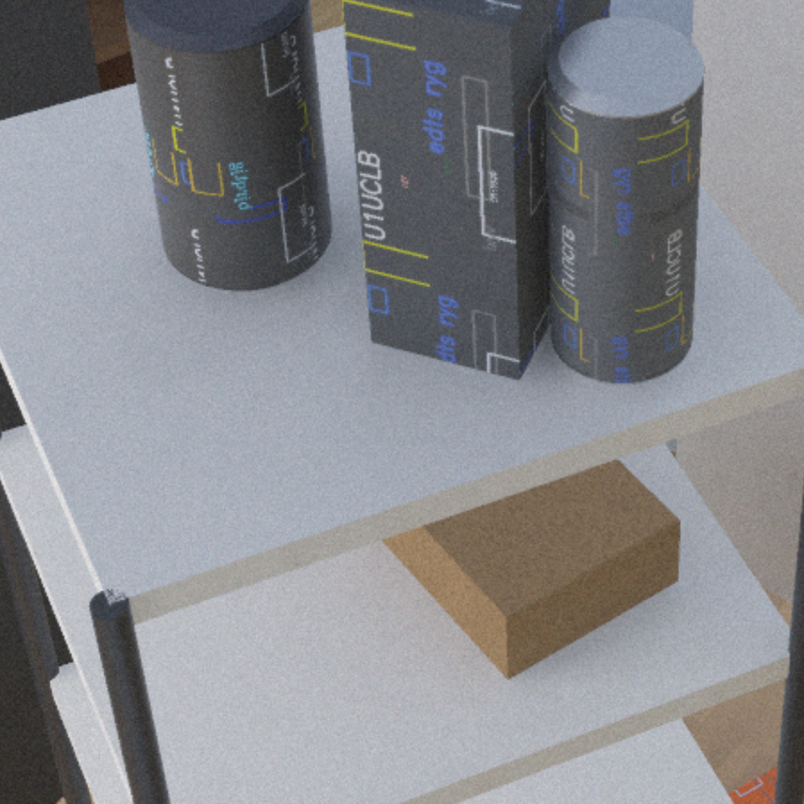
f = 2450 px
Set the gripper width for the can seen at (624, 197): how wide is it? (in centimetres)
5.2 centimeters.

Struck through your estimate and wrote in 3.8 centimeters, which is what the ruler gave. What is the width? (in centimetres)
3.8 centimeters.

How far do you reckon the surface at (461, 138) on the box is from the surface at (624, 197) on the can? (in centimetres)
4.3 centimeters.

